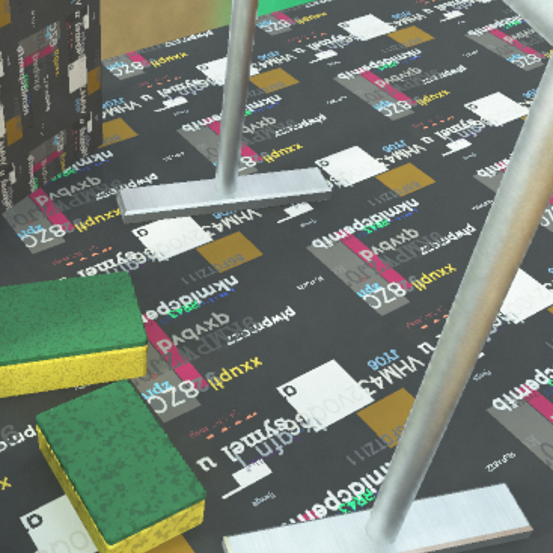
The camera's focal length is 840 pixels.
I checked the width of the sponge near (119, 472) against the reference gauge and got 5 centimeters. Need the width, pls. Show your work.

Real size = 5.0 cm (your figure)
No estimate is needed, so the answer is 5.0 cm.
